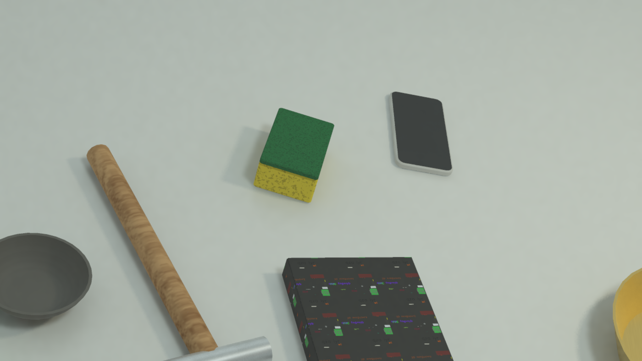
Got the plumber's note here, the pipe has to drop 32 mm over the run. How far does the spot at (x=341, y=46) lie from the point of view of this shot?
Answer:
Approximately 1502 mm.
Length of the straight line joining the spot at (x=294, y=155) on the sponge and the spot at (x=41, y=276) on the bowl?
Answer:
roughly 309 mm
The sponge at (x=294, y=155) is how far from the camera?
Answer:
I'd say 1245 mm.
